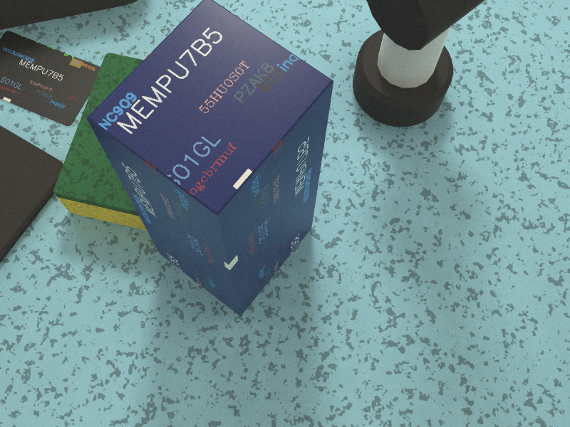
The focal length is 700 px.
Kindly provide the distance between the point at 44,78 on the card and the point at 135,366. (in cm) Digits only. 22.9
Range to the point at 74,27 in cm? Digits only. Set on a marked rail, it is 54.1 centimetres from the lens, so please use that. 54.1
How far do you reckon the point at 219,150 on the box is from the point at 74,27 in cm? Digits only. 31.1
